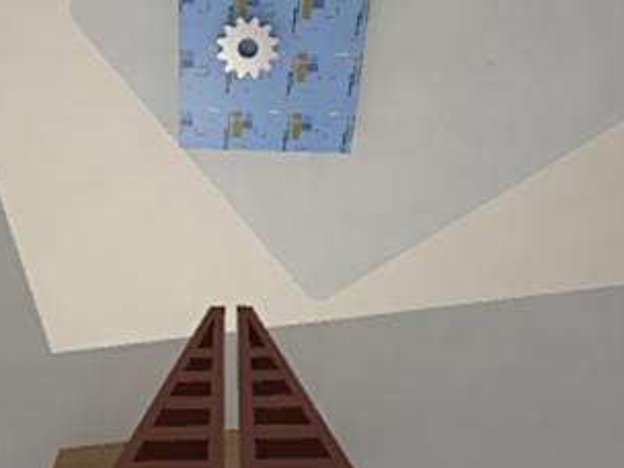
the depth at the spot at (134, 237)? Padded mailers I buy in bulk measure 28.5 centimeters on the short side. I'd say 47.7 centimeters.
